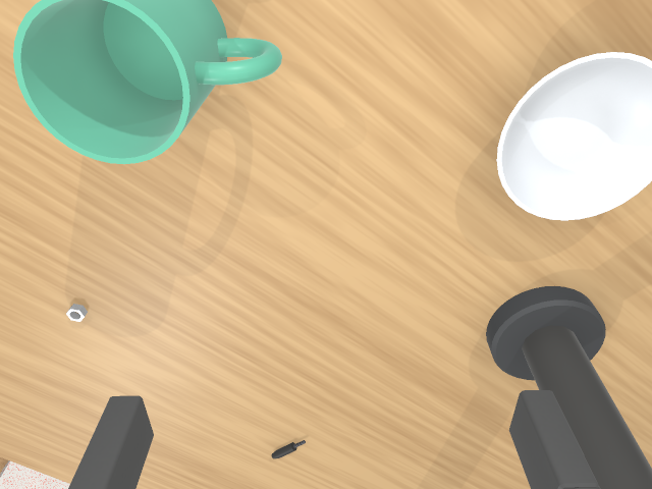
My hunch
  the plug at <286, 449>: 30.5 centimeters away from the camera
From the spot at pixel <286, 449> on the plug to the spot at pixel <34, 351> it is 25.5 centimeters.
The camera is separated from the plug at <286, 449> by 50.2 centimeters.
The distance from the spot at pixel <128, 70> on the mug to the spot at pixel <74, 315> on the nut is 21.8 centimeters.
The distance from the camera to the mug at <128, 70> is 29.9 centimeters.
